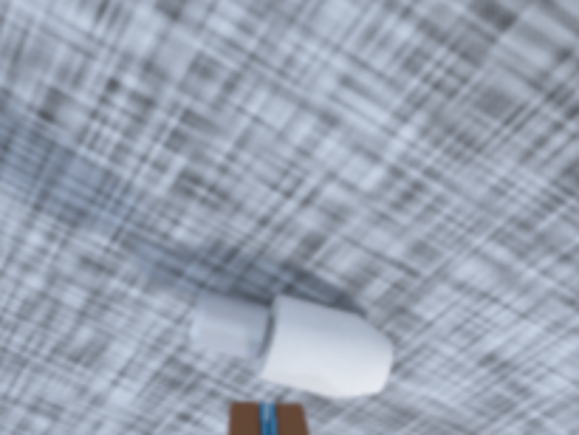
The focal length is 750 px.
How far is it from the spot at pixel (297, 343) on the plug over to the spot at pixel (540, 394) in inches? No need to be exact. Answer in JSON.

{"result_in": 2}

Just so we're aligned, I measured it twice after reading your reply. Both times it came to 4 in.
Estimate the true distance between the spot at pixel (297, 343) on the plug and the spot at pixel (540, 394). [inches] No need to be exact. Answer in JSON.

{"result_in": 4}

